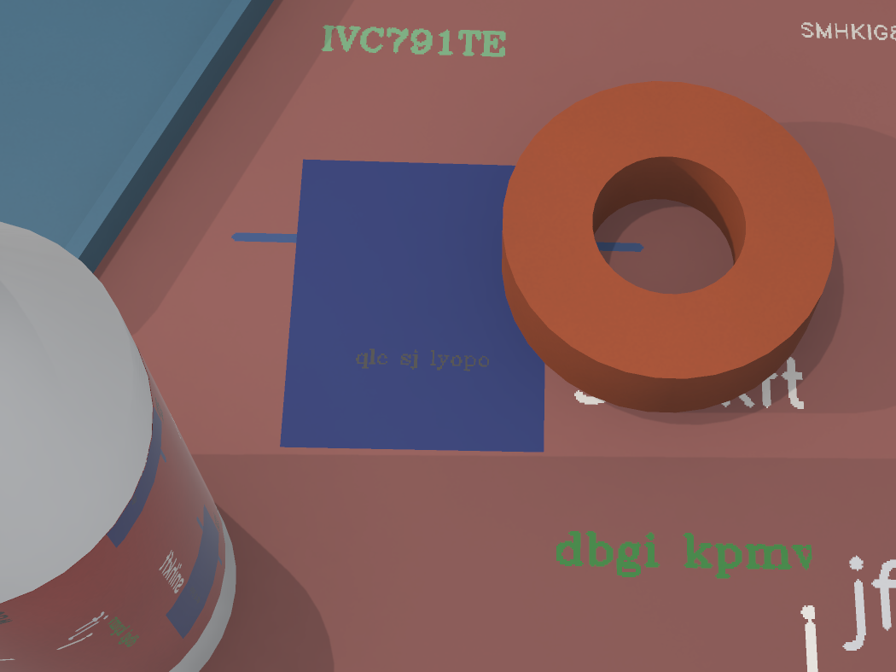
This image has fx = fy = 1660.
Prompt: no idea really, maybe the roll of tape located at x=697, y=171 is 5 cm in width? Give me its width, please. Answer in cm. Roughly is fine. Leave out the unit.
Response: 7

